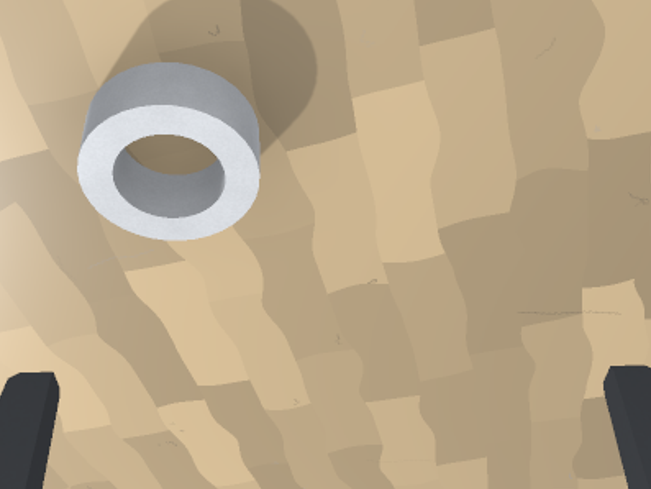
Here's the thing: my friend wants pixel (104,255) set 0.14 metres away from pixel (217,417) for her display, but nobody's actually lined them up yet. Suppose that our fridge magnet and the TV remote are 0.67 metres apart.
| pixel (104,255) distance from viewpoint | 0.3 metres |
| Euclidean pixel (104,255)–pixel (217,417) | 0.11 metres |
